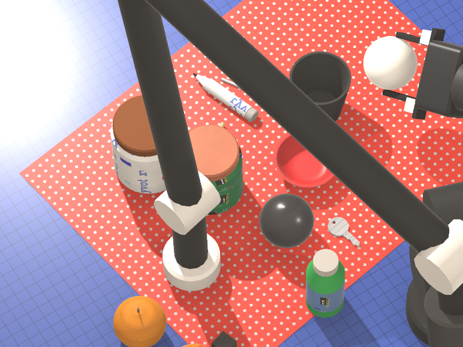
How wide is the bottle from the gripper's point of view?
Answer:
0.05 m
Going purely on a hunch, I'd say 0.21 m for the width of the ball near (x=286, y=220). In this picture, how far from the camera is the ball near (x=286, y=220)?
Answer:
3.28 m
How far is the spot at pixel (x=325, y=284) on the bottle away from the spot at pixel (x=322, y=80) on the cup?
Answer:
0.32 m
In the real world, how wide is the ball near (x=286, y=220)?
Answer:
0.07 m
